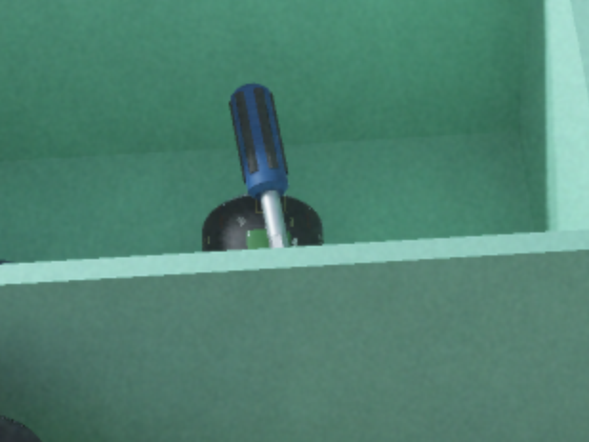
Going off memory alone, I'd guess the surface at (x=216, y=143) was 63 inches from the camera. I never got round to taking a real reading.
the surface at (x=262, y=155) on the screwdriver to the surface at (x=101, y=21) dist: 4.7 inches
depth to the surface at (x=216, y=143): 44.4 inches
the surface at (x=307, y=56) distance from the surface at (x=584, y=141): 9.3 inches
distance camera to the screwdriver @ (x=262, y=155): 39.6 inches
